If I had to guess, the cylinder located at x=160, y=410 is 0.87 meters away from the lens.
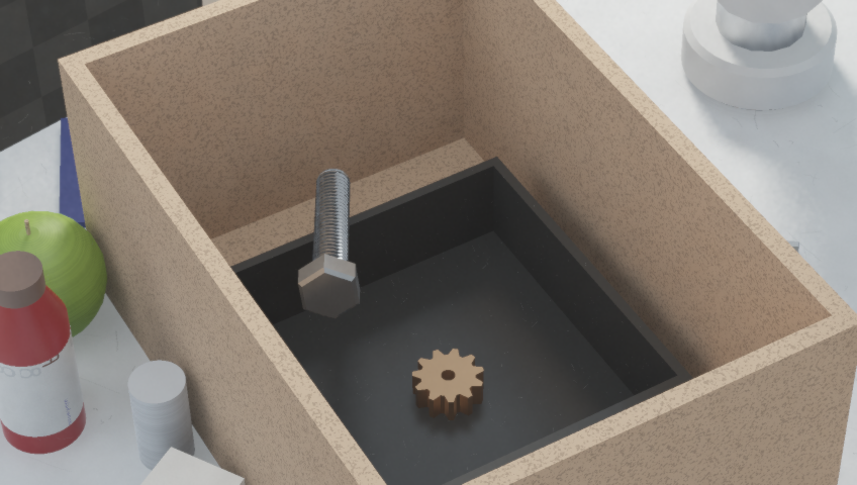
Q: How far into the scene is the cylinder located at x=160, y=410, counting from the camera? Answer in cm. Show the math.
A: True span ≈ 5.0 cm
Edges: (153, 360), (166, 450)
Span in pixels = sqrt((166 - 153)^2 + (450 - 360)^2) = 91 px
Focal length ≈ 2420 px
Depth = focal length * true span / span in pixels = 2420 * 5.0 / 91 = 133.0 cm
